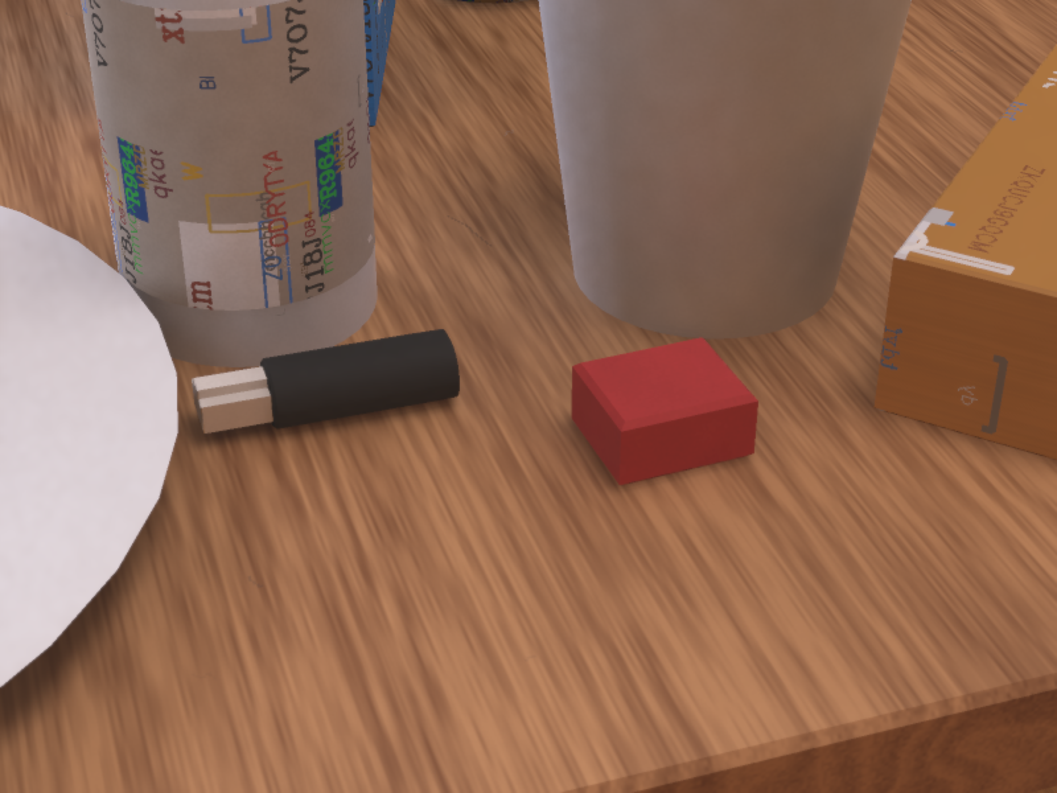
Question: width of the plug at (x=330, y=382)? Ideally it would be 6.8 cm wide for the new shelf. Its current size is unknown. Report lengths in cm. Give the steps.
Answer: Distance ≈ 39.8 cm
Edge pixels: (320, 350), (332, 417)
Size in the image = sqrt((332 - 320)^2 + (417 - 350)^2) = 68 px
Focal length ≈ 1870 px
Real size = distance * size in the image / focal length = 39.8 * 68 / 1870 = 1.4 cm
